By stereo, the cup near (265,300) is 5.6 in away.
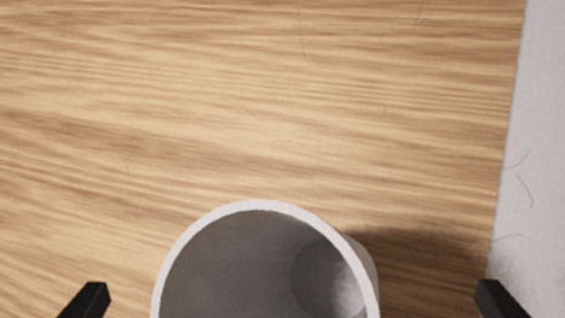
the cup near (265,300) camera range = 5.6 in
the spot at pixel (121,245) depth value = 7.8 in
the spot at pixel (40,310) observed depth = 8.2 in
